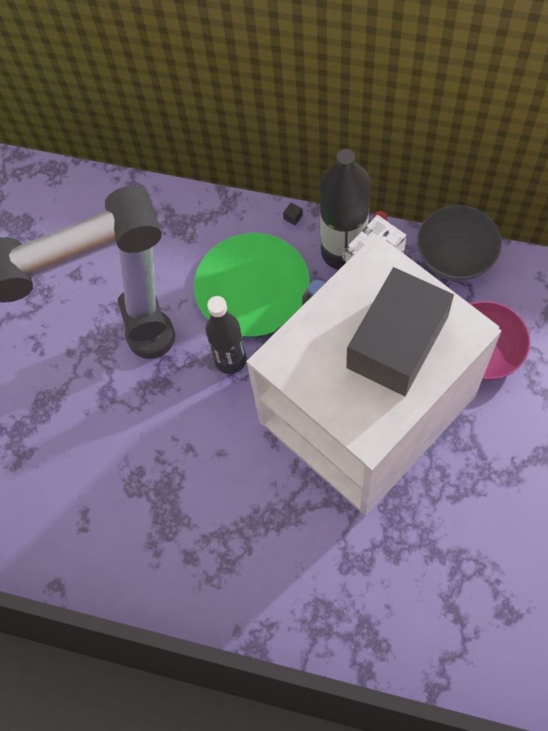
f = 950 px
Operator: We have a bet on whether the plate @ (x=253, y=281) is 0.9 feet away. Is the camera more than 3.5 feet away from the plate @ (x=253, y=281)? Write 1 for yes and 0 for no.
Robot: 1
